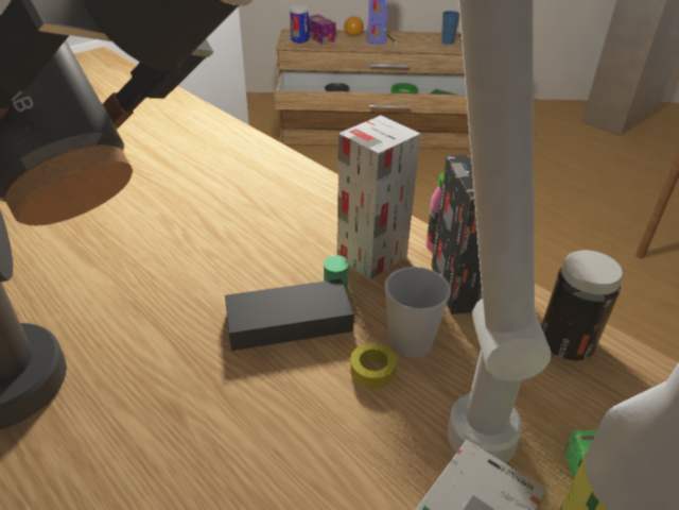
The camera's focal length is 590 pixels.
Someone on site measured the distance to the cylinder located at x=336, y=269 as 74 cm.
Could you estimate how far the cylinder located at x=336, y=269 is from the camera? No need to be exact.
74 cm

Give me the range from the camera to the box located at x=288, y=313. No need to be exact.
approx. 69 cm

